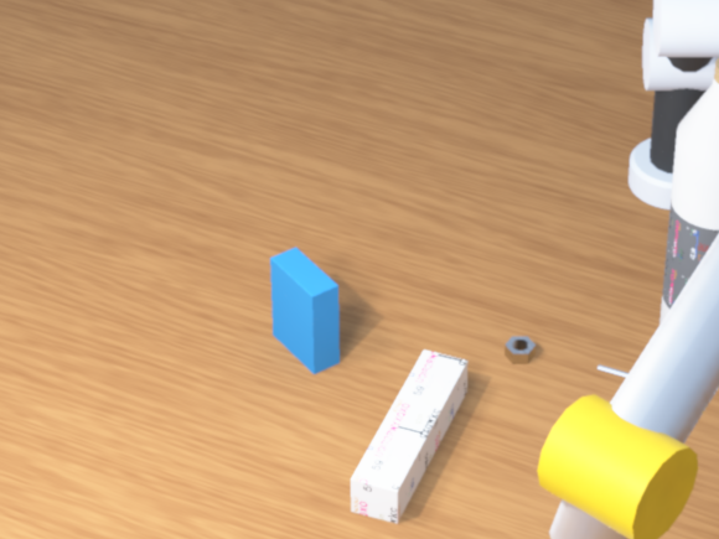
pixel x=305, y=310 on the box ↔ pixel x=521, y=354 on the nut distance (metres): 0.21
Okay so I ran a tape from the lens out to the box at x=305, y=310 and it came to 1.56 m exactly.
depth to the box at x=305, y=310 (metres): 1.56
